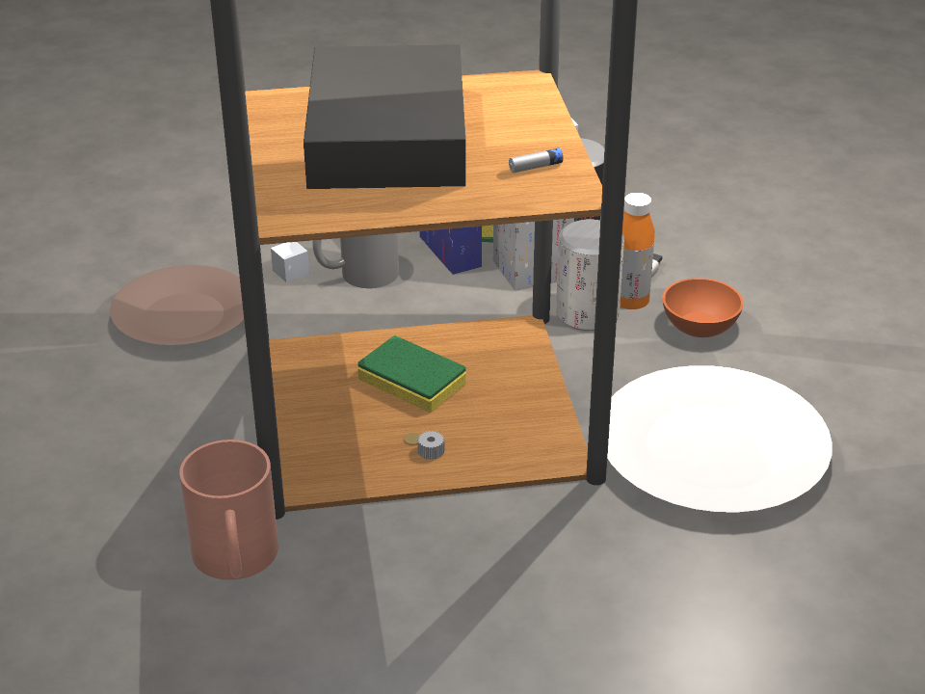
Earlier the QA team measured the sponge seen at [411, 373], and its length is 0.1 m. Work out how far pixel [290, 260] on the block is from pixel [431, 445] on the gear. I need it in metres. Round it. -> approx. 0.4 m
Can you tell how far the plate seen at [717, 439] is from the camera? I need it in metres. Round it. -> approx. 1.5 m
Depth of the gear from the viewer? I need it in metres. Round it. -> approx. 1.5 m
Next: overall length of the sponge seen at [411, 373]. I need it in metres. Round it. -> 0.1 m
